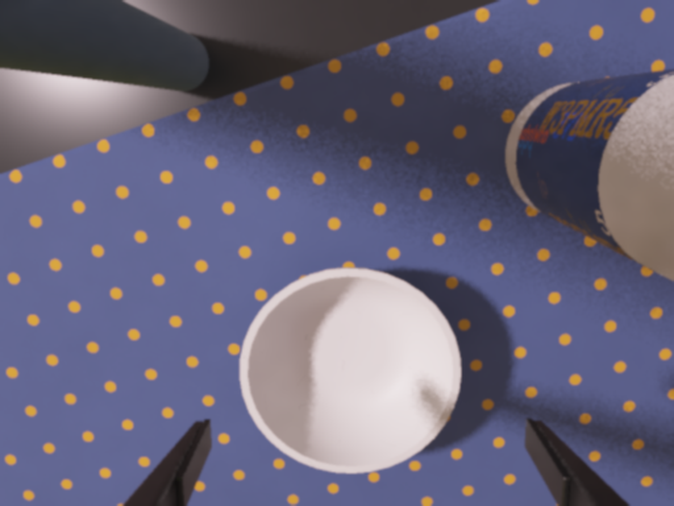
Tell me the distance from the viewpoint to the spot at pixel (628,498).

It's about 270 millimeters away.

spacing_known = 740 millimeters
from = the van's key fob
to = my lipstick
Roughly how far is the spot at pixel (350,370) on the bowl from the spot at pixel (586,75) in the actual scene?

About 153 millimeters.

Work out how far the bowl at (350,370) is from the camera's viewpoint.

It's about 253 millimeters away.

